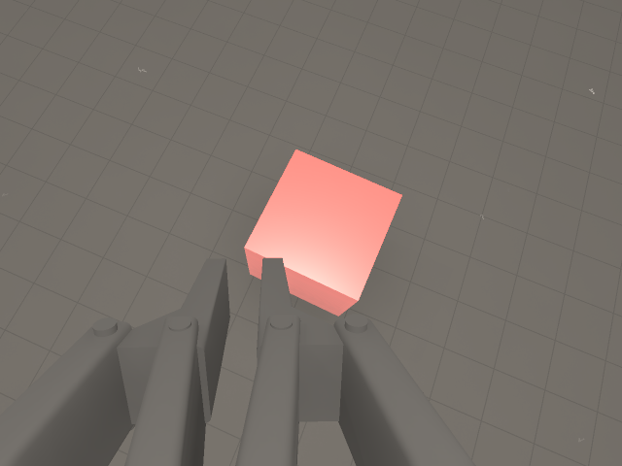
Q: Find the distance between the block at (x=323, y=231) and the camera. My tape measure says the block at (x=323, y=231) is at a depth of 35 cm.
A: 35 cm.
